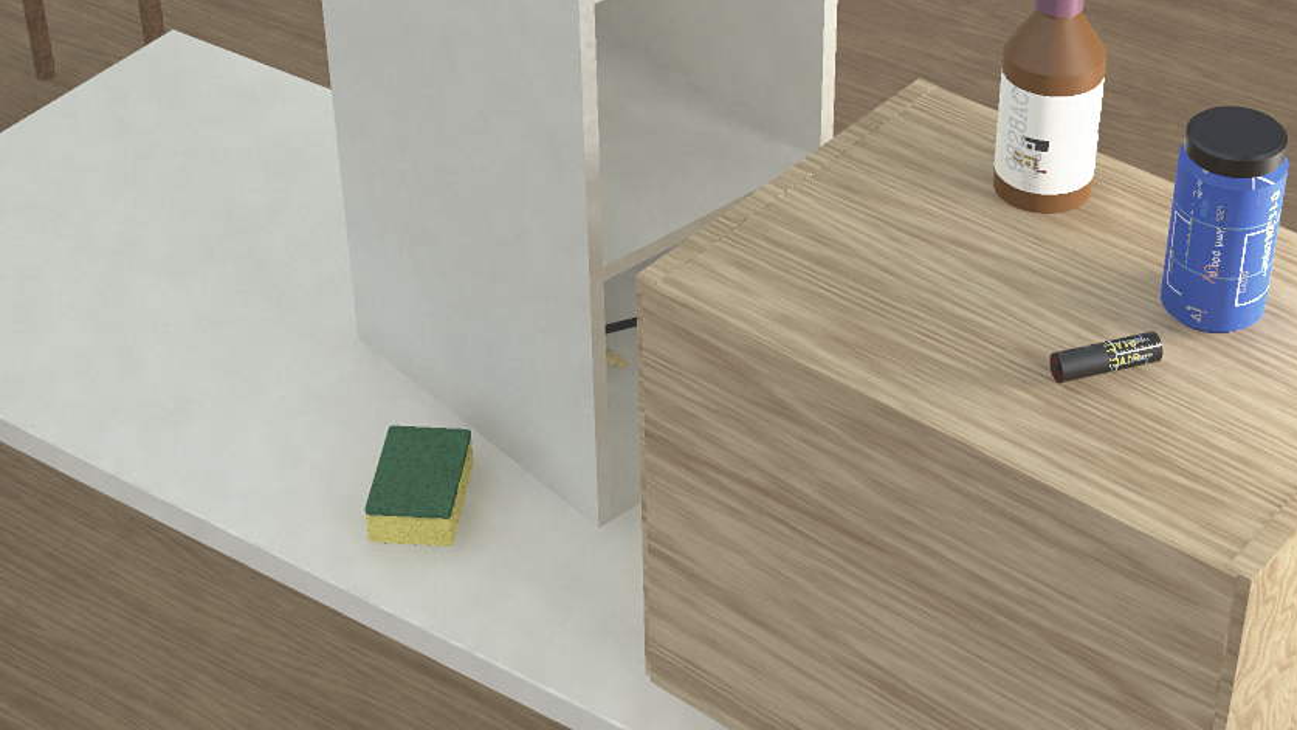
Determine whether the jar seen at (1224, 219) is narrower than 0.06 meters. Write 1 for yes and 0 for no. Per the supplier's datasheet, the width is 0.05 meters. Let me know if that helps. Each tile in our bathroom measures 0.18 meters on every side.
1.
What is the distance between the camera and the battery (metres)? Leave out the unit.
1.15
